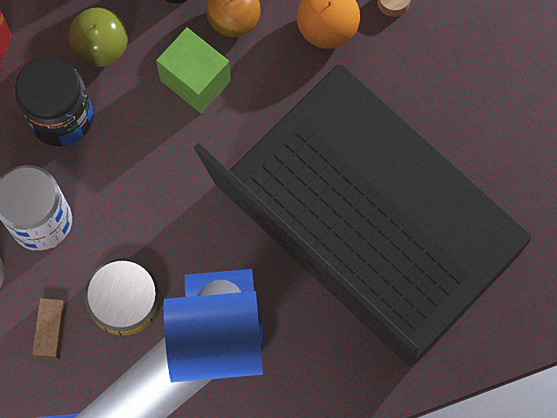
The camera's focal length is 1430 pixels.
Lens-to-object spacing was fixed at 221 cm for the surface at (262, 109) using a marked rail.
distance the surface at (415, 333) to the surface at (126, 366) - 43 cm.
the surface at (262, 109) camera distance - 221 cm.
